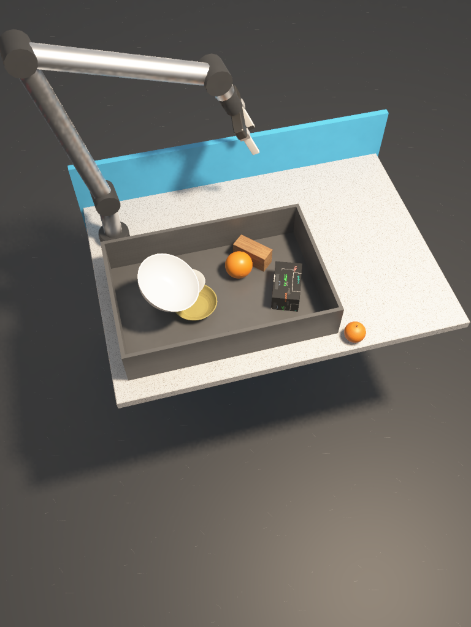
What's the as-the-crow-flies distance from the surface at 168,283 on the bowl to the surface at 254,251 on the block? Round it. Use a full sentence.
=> Between the surface at 168,283 on the bowl and the surface at 254,251 on the block, the distance is 28 centimetres.
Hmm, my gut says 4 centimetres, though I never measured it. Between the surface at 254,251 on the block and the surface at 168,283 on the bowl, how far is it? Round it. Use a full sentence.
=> From the surface at 168,283 on the bowl to the surface at 254,251 on the block it is 28 centimetres.
